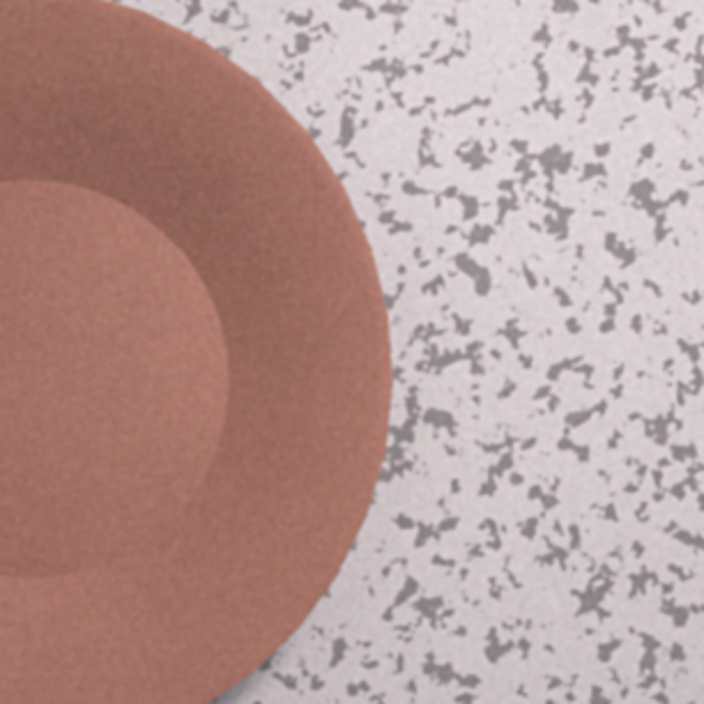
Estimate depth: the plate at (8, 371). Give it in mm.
207 mm.
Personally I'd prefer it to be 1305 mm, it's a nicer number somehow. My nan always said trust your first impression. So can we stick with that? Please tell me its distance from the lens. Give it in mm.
207 mm.
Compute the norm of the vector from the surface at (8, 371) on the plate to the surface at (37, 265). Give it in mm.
25 mm.
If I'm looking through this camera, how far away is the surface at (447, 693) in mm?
214 mm.
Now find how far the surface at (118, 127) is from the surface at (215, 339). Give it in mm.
51 mm.
